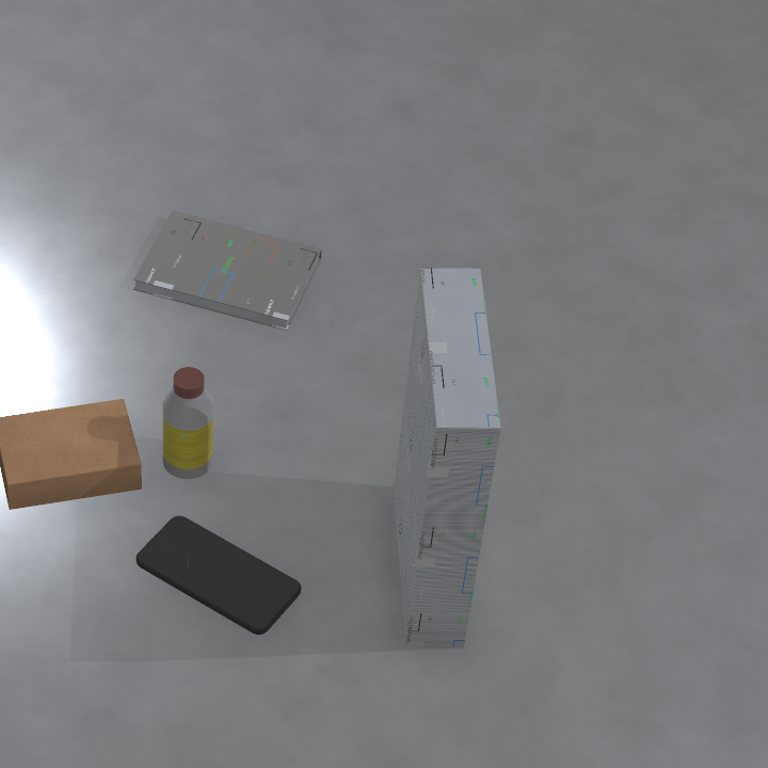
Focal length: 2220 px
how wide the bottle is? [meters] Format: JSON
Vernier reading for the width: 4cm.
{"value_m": 0.04}
